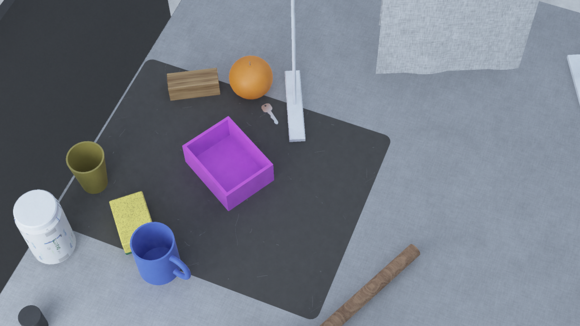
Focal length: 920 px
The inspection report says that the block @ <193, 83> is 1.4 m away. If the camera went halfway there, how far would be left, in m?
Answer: 0.7
